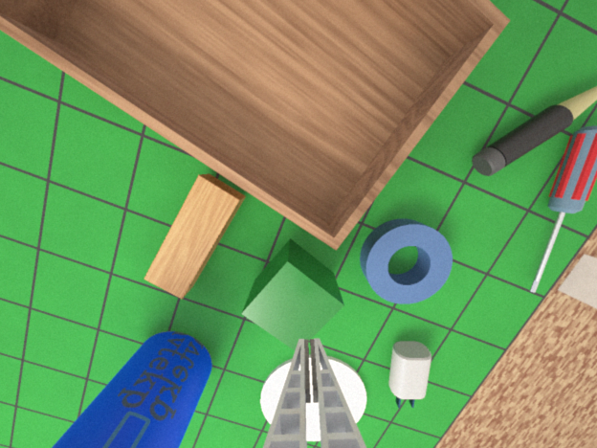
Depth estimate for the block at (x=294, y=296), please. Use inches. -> The camera is 5.9 in from the block at (x=294, y=296).
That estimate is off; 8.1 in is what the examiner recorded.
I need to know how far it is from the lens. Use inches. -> I'll go with the given 8.1 in.
